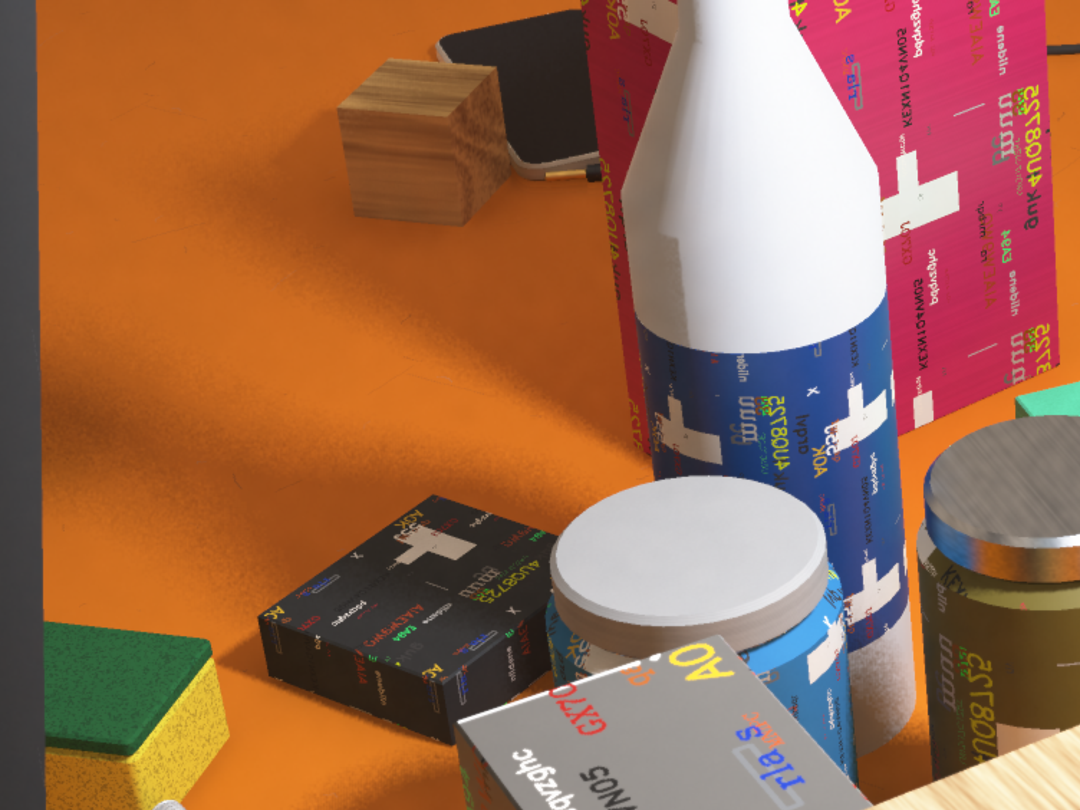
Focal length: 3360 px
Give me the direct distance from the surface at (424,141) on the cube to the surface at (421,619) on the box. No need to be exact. 34 centimetres.
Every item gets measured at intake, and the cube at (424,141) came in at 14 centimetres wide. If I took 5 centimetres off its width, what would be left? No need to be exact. 9 centimetres.
